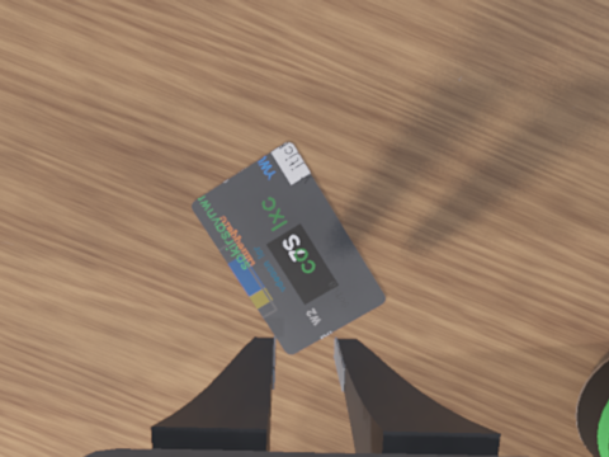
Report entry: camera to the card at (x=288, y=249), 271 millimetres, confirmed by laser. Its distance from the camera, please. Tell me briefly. The camera sees the card at (x=288, y=249) at a depth of 271 millimetres.
